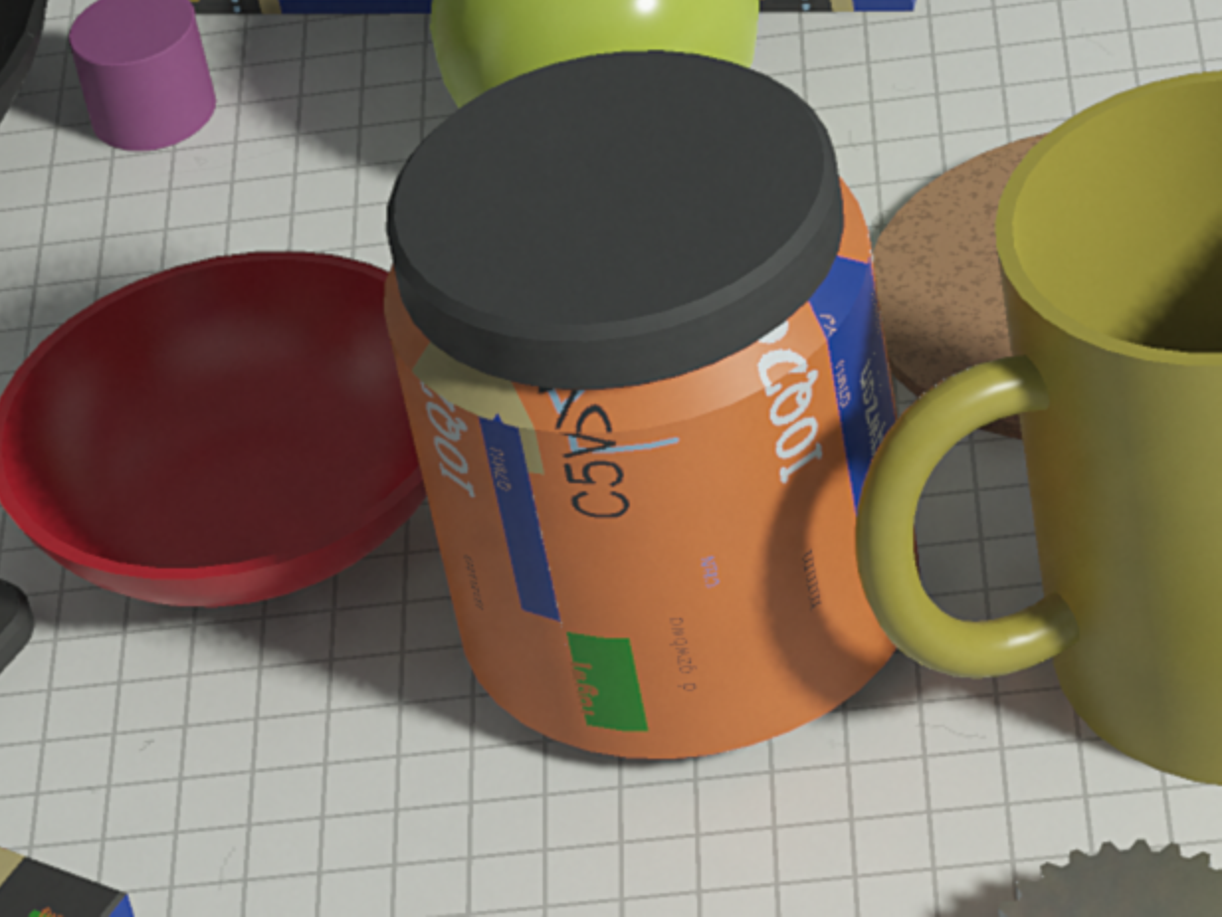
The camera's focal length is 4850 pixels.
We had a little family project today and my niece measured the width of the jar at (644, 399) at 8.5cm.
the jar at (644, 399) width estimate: 8.5cm
